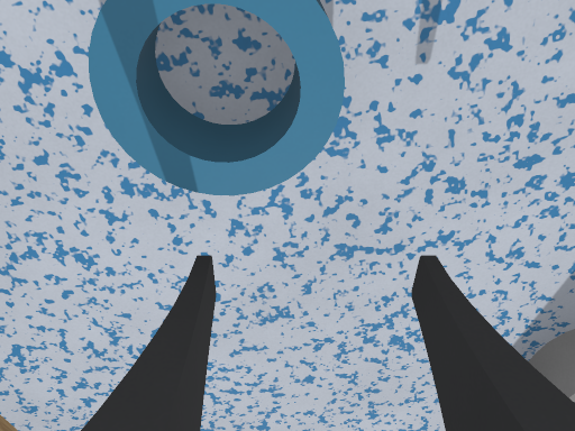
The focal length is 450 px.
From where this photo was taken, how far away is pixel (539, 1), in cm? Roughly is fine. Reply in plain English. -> Relative to the camera, pixel (539, 1) sits at a depth of 10 cm.
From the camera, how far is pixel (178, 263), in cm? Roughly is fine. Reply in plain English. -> The camera is separated from pixel (178, 263) by 14 cm.
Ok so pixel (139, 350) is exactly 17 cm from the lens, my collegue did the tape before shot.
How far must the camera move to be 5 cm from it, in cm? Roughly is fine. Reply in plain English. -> That comes to 12 cm.
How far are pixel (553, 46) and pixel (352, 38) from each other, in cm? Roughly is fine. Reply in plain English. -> Going straight from pixel (553, 46) to pixel (352, 38) covers 5 cm.
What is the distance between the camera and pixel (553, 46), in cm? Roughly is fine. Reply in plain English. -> The camera sees pixel (553, 46) at a depth of 11 cm.
